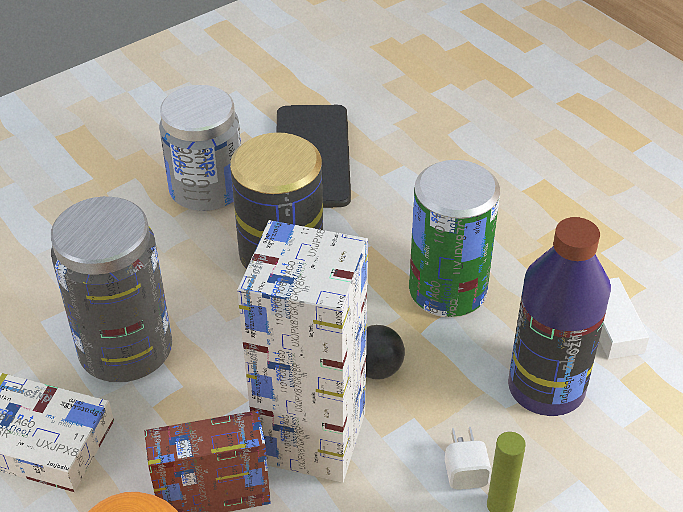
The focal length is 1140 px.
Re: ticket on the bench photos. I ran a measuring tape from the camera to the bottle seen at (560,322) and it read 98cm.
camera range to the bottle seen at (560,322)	98cm
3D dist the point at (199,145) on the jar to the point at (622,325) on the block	47.3cm
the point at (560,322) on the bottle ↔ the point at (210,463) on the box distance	32.2cm
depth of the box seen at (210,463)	94.6cm
